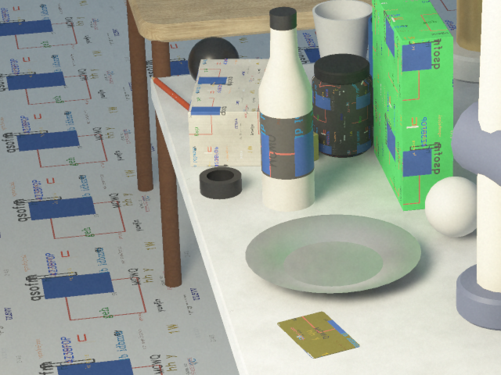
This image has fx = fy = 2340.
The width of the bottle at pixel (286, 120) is 6 cm.
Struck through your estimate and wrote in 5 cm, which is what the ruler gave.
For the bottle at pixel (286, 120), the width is 5 cm.
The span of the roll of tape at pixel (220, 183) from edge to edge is 4 cm.
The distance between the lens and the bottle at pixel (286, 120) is 222 cm.
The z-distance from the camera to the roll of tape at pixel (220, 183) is 229 cm.
